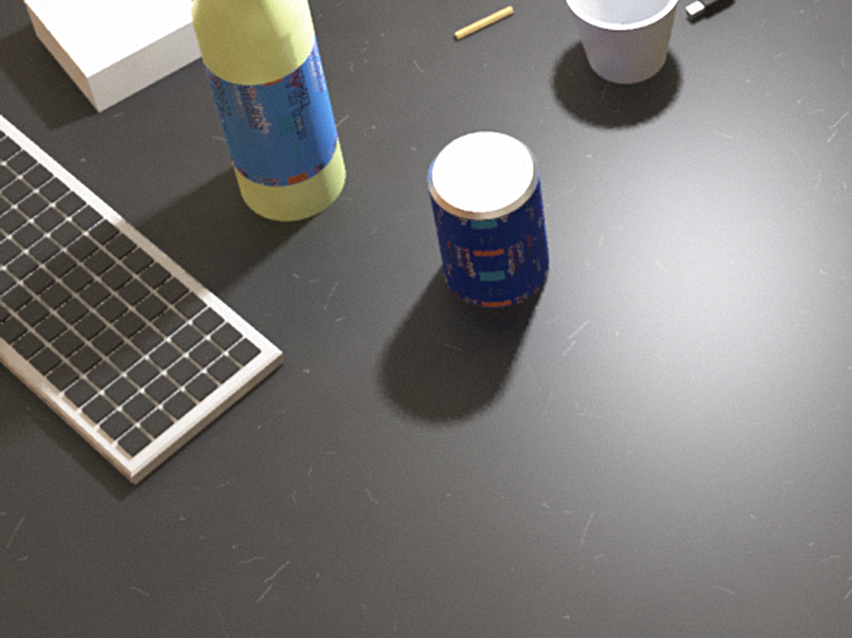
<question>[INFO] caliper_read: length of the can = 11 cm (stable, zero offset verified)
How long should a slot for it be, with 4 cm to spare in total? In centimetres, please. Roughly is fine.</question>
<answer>15</answer>
